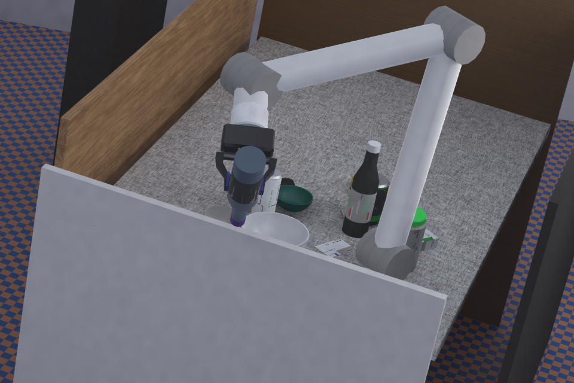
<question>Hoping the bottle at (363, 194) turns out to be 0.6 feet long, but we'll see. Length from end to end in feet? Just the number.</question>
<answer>0.8</answer>
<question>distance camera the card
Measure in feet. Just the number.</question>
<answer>13.4</answer>
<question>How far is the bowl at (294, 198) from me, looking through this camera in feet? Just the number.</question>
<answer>14</answer>
